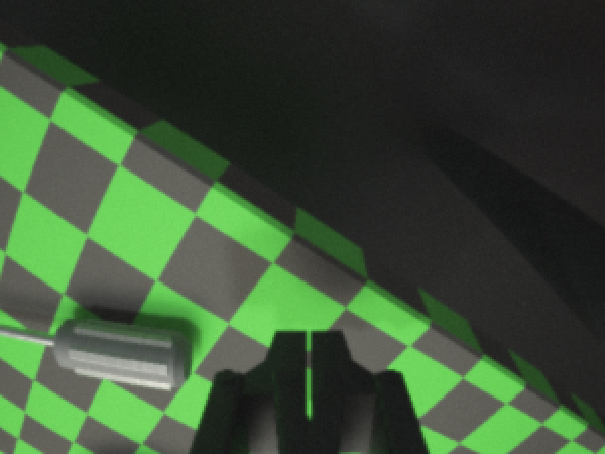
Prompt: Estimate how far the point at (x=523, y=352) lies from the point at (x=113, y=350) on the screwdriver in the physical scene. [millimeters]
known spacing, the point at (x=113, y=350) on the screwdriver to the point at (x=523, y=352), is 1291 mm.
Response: 1291

